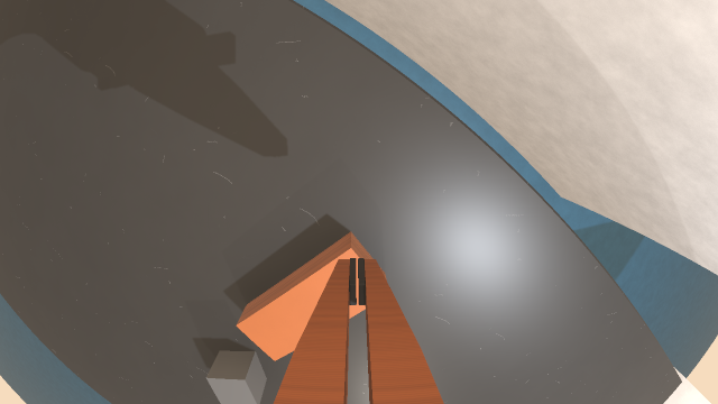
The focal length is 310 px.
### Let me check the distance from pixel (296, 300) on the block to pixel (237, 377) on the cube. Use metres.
0.09 meters

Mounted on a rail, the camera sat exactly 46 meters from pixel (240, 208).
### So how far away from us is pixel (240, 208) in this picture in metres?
That 46 meters doesn't fit this picture. I'd estimate 0.198 meters.

